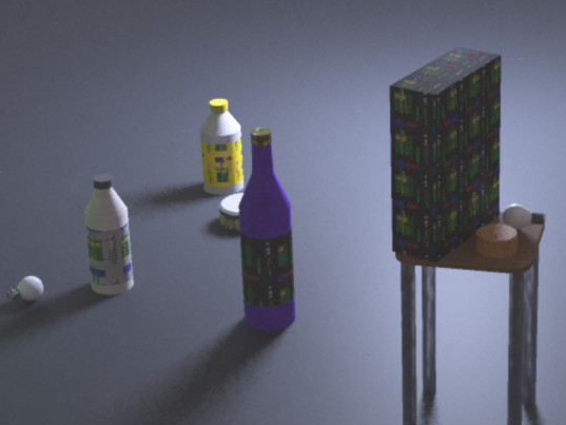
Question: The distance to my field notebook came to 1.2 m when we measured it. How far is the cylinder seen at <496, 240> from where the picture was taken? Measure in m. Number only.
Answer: 2.18

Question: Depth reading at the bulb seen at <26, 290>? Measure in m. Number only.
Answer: 2.7

